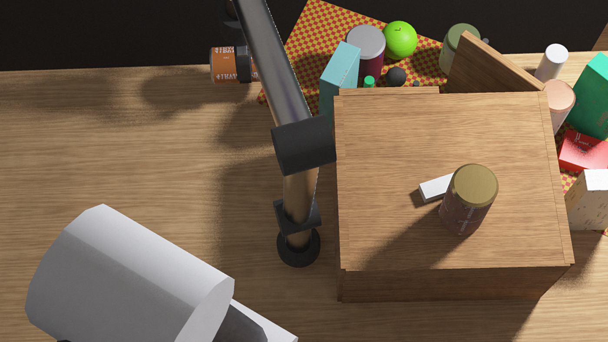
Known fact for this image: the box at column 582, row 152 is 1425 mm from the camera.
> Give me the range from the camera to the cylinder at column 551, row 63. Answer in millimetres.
1443 mm
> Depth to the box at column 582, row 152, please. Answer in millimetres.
1425 mm
